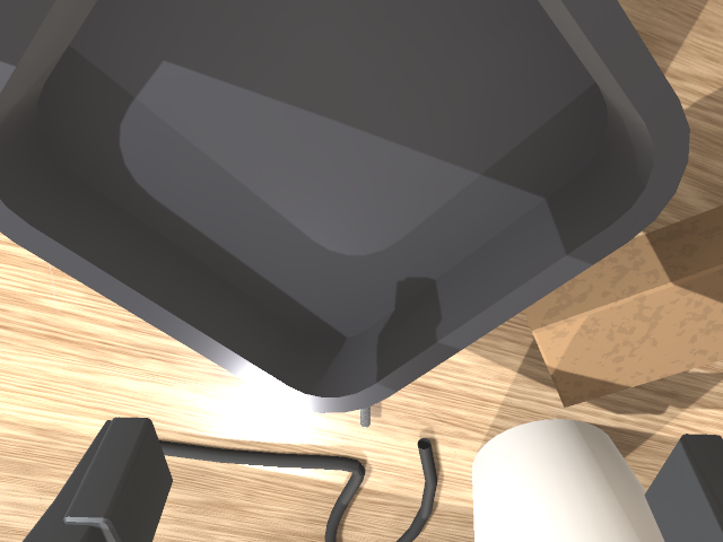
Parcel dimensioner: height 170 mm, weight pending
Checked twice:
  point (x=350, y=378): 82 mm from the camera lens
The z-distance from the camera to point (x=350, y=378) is 82 mm.
